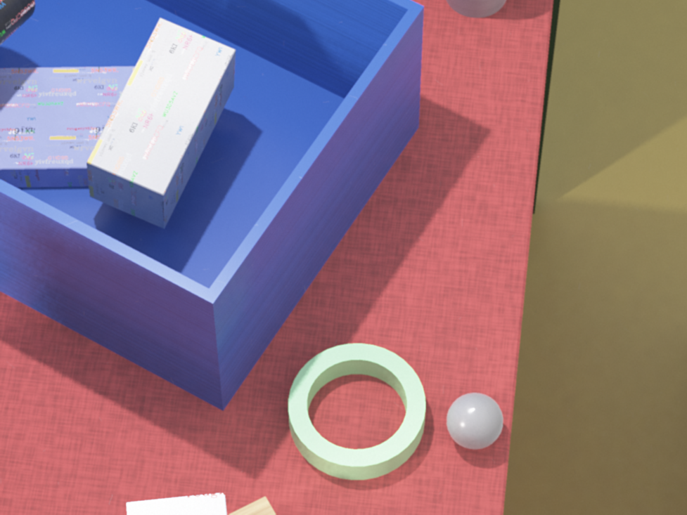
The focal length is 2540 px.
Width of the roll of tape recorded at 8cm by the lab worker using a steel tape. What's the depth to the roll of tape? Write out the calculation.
True size ≈ 8.0 cm (given)
Endpoints: (288, 411), (425, 411)
Size in pixels = 425 - 288 = 137 px
Depth = focal length * true size / size in pixels = 2540 * 8.0 / 137 = 148.3 cm
